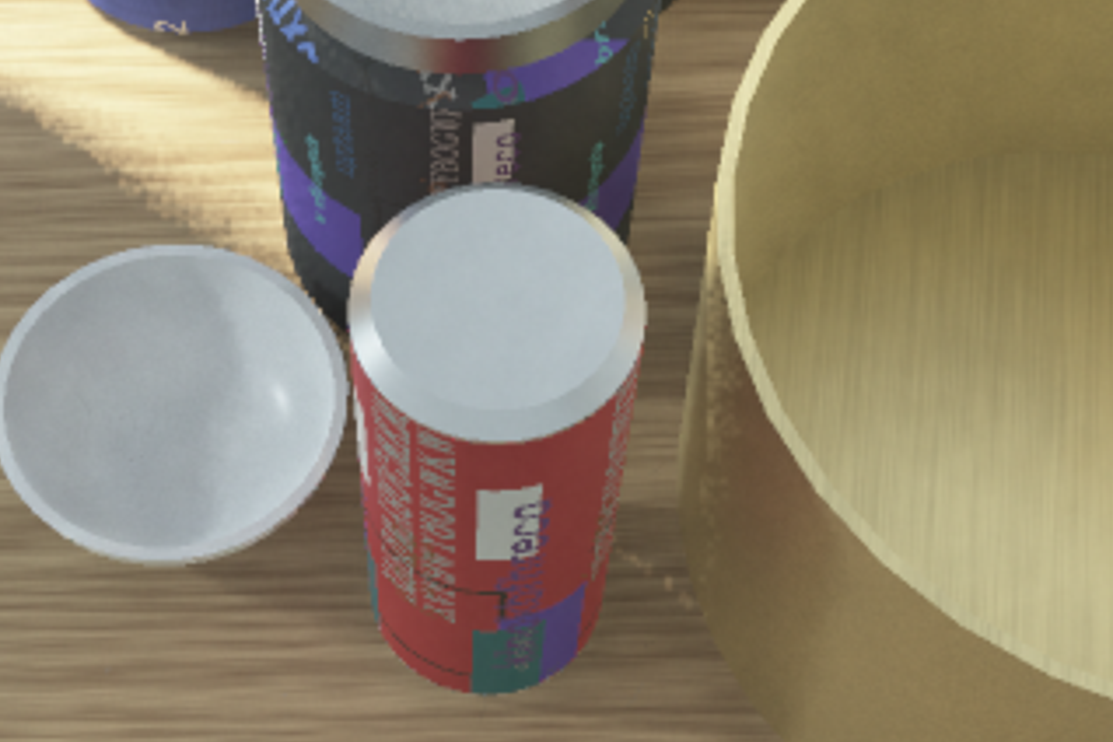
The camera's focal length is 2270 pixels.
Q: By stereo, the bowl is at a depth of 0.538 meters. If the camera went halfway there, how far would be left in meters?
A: 0.269 meters.
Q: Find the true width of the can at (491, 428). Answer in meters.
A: 0.05 meters.
